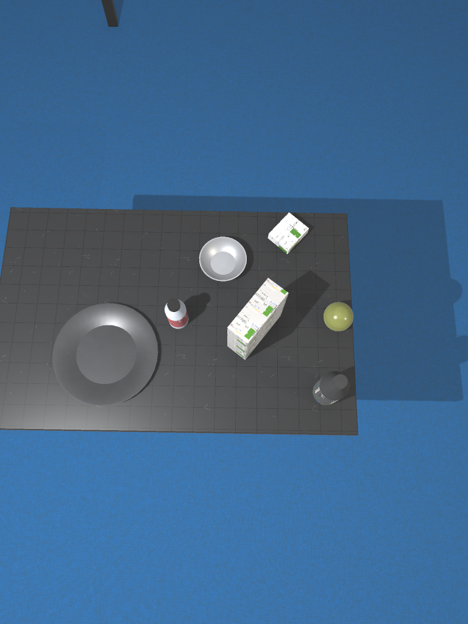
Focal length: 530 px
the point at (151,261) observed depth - 1.39m
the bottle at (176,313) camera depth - 1.24m
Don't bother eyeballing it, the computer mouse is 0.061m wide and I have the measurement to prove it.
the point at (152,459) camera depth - 2.15m
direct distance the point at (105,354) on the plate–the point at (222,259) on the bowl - 0.39m
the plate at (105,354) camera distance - 1.32m
